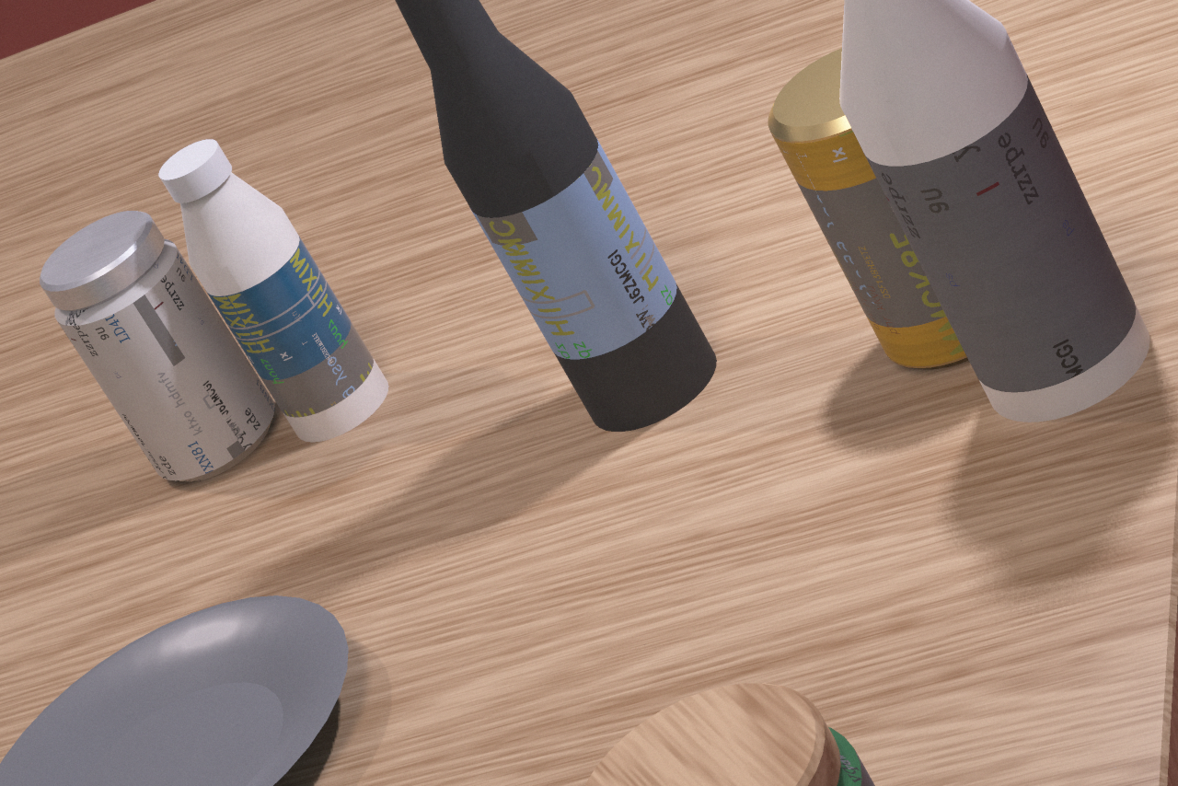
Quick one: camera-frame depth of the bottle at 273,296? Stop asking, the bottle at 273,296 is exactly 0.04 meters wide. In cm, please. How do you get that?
Actual size = 4.0 cm (given)
Opposite edges: (222, 316), (313, 260)
Apparent size = sqrt((313 - 222)**2 + (316 - 260)**2) = 107 px
Focal length ~ 3490 px
Distance = focal length * actual size / apparent size = 3490 * 4.0 / 107 = 130.5 cm
